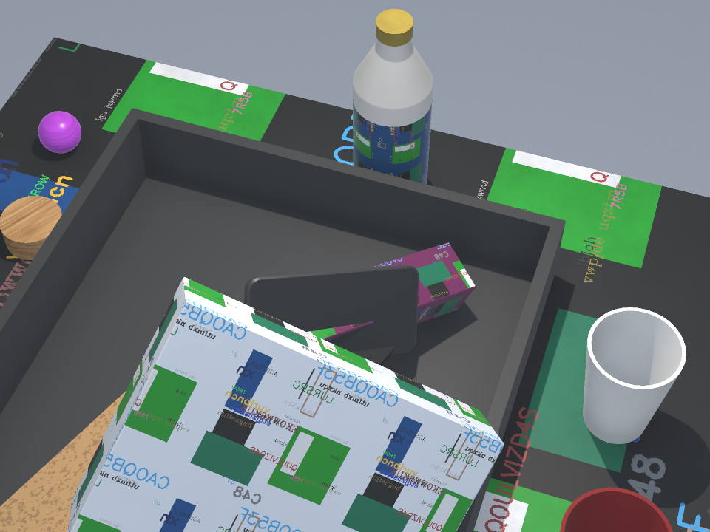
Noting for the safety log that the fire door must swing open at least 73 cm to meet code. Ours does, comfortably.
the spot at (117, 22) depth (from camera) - 220.9 cm
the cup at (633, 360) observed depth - 96.7 cm
